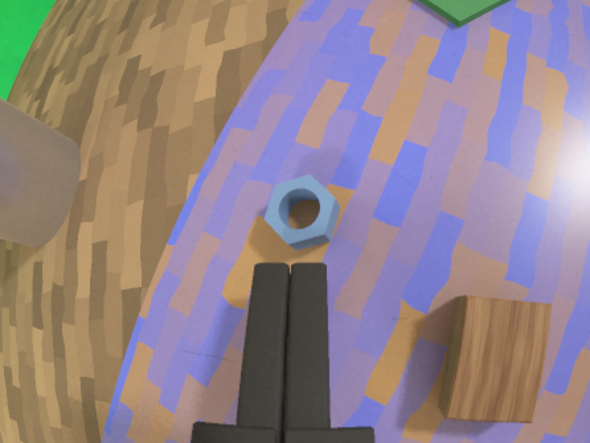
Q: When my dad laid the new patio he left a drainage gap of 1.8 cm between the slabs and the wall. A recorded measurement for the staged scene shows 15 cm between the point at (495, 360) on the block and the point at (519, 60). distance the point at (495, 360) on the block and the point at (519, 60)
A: 15 cm
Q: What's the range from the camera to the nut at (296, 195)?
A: 14 cm
